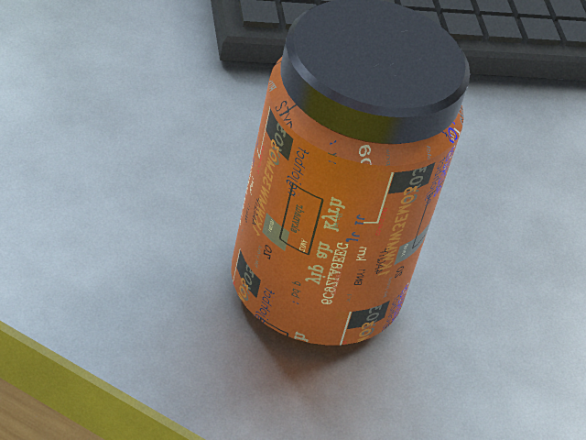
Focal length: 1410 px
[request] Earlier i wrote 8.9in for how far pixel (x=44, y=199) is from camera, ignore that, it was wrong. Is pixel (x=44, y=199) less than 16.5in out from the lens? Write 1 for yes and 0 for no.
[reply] 0
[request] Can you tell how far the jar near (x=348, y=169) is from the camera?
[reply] 17.7in
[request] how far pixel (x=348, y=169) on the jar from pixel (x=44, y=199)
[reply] 5.8in
